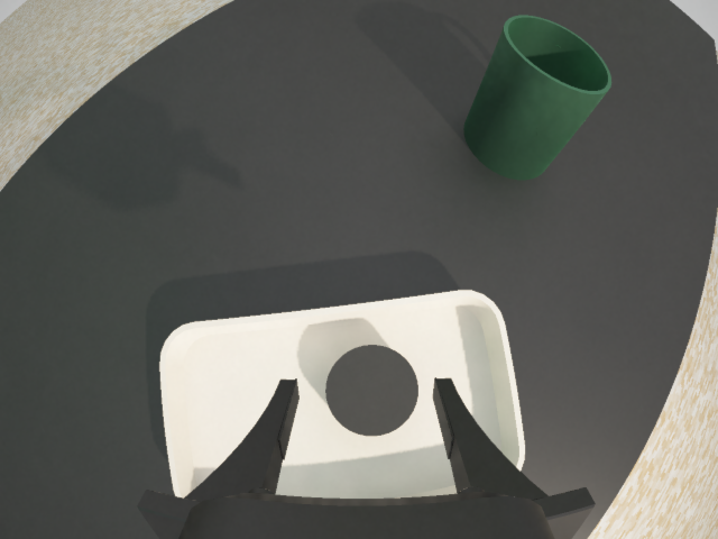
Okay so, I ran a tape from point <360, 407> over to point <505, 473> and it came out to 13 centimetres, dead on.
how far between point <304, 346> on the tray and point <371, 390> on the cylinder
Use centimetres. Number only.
5.2
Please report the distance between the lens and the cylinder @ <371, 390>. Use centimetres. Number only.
19.2
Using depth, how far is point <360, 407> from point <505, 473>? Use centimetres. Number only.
13
